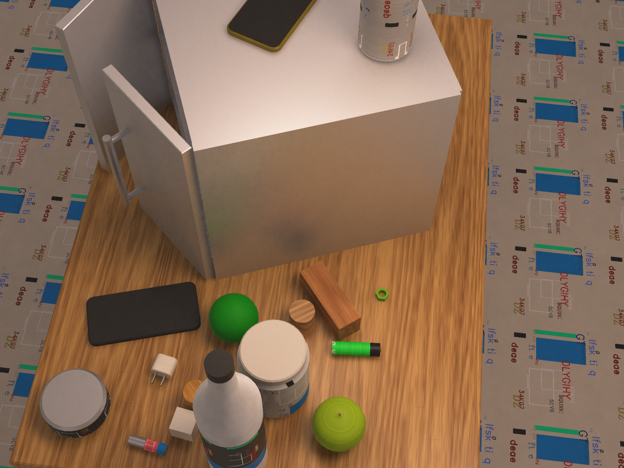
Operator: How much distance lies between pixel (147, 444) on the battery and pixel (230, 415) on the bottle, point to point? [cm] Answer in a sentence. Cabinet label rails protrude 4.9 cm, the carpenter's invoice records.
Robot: They're about 23.7 cm apart.
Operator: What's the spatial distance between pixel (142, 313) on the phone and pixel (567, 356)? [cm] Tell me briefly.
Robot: ~121.2 cm
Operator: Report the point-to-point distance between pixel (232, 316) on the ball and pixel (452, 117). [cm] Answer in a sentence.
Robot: They're about 37.9 cm apart.
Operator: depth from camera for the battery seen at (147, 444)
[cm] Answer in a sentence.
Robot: I'd estimate 115.9 cm.
